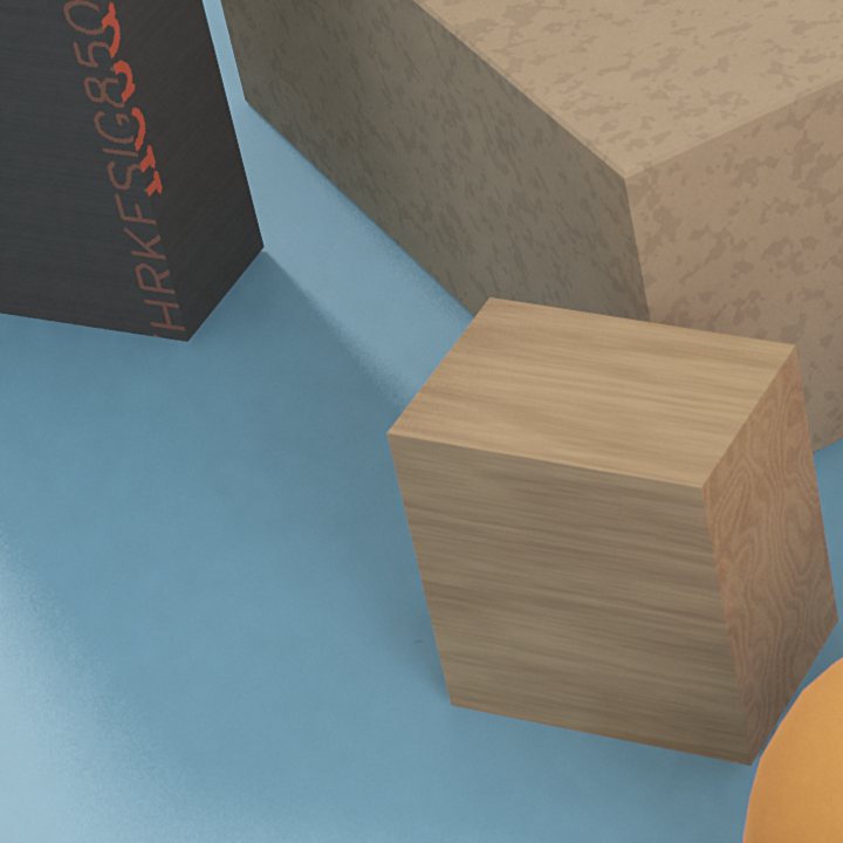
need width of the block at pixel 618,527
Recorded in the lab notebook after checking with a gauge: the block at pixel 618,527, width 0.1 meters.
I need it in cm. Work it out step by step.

Physical size = 10.0 cm, as given
There's nothing to calculate: the width is 10.0 cm.
